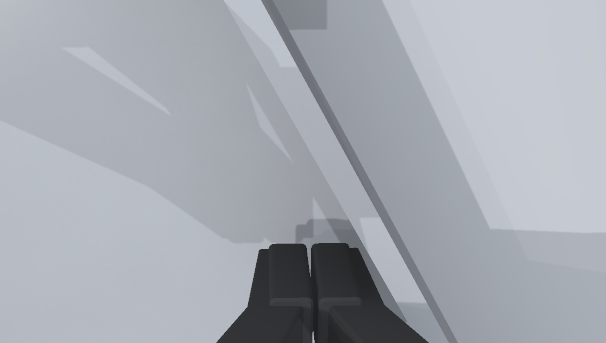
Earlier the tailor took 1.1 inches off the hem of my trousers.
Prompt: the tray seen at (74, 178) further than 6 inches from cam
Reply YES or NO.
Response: NO

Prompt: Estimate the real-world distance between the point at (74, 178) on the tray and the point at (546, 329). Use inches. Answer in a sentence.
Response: Going straight from the point at (74, 178) on the tray to the point at (546, 329) covers 4.9 inches.

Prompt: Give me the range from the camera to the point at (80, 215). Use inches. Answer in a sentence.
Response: The camera sees the point at (80, 215) at a depth of 5.3 inches.

